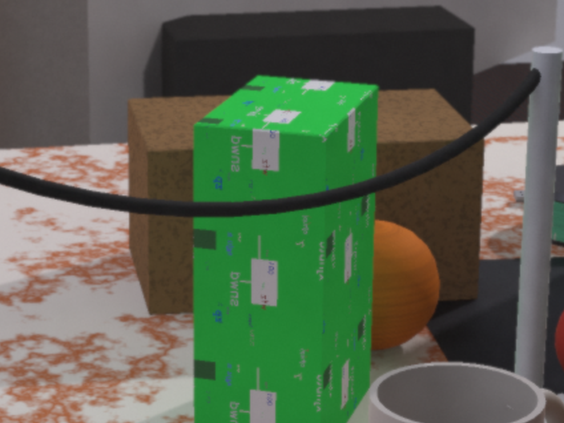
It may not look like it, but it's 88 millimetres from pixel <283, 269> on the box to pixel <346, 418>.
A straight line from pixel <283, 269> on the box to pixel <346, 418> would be 88 millimetres long.
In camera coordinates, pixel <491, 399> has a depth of 652 millimetres.
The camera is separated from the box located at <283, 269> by 729 millimetres.
